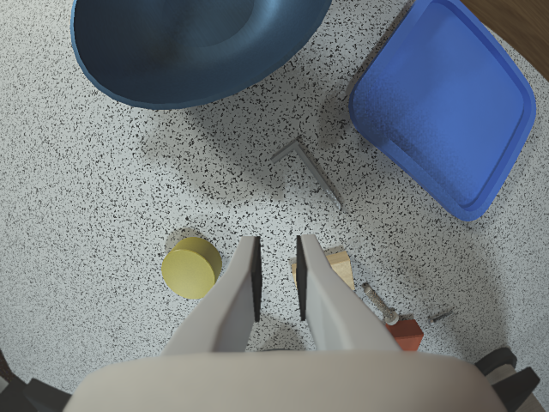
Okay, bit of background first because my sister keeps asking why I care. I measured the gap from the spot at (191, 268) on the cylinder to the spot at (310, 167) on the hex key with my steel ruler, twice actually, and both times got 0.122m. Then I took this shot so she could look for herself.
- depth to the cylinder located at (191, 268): 0.202m
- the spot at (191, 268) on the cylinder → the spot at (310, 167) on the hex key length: 0.122m
